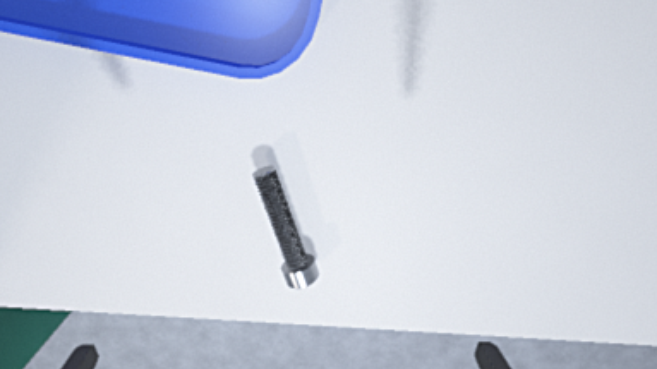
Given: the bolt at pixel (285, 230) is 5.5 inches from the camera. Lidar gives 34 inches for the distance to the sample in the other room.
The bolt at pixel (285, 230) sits 5.5 inches from the camera.
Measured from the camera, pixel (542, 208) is 6 inches away.
